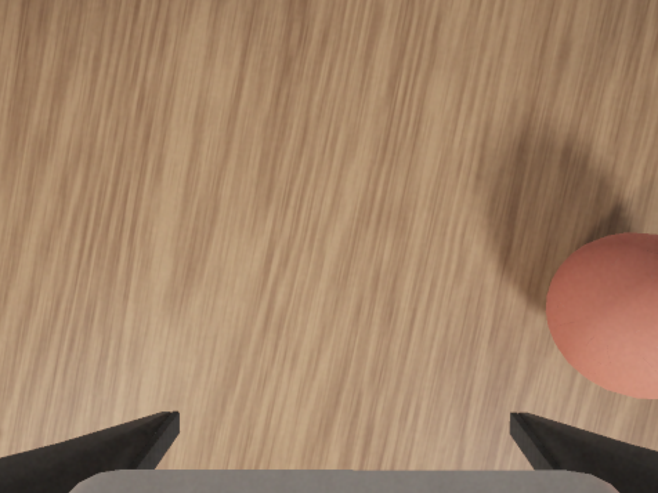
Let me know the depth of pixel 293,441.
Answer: 24.7 cm or so.
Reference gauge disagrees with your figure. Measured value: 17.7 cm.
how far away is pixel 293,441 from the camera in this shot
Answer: That's given as 17.7 cm.
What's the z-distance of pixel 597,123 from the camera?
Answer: It's 16.1 cm away.
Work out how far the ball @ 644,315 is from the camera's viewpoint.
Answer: The camera is 11.8 cm from the ball @ 644,315.
